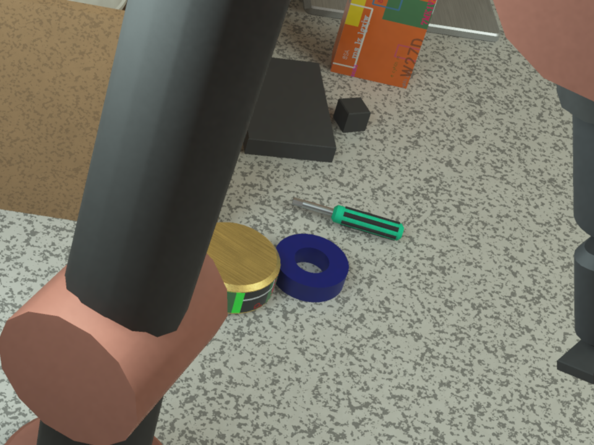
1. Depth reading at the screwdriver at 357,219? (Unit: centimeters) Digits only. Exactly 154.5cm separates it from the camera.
154.5
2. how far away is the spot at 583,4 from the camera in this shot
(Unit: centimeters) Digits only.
63.3
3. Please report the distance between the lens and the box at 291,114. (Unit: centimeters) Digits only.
165.7
